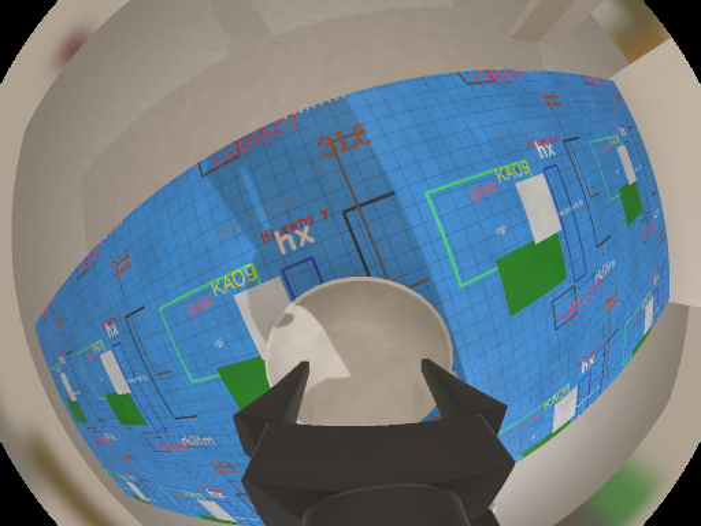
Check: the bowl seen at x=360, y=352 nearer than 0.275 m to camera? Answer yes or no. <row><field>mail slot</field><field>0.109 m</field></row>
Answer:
Yes
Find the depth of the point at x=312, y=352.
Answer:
About 0.213 m
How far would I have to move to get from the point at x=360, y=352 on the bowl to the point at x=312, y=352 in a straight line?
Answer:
About 0.044 m
